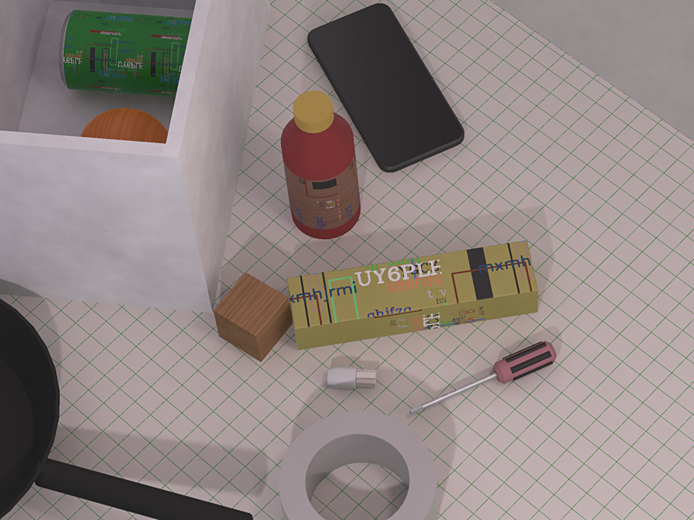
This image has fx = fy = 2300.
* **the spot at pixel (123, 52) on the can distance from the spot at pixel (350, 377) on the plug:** 0.3 m
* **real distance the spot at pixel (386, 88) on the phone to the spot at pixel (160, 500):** 0.4 m
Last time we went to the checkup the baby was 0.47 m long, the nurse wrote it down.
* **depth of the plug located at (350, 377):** 1.7 m
